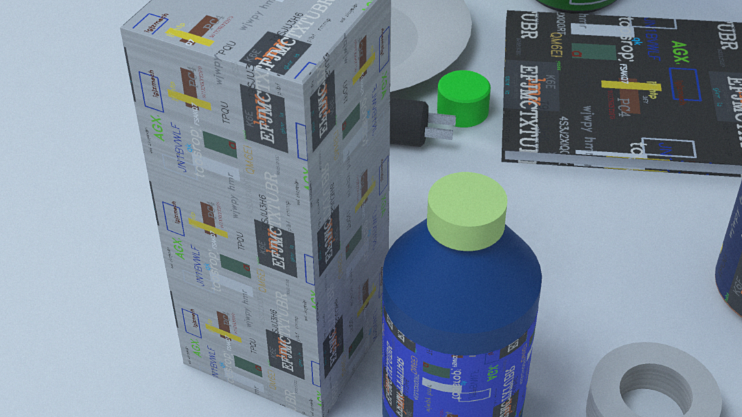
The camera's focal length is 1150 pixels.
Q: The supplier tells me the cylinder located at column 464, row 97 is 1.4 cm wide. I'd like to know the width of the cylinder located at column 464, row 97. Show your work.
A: Physical size = 1.4 cm, as given
No estimate is needed, so the answer is 1.4 cm.
